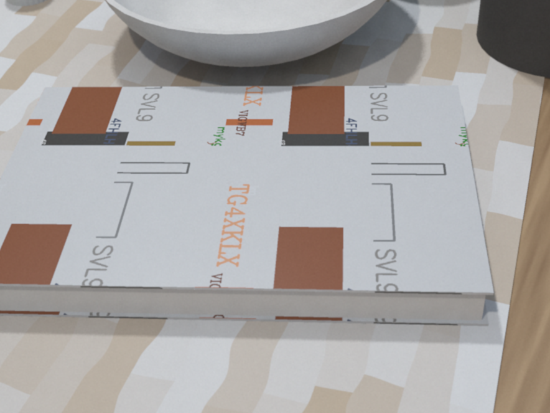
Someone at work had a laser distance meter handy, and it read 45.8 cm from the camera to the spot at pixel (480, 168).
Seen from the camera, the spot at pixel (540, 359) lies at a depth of 36.2 cm.
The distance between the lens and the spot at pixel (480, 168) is 45.8 cm.
